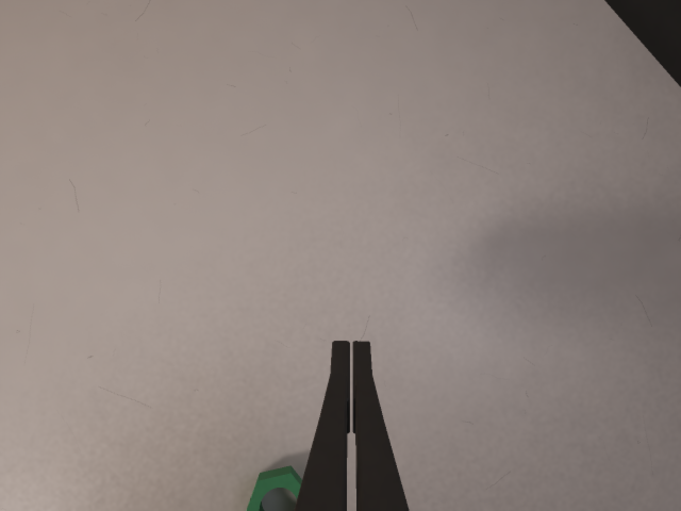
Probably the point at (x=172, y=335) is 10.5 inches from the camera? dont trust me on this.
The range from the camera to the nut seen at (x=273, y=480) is 7.3 inches.
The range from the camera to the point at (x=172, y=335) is 8.1 inches.
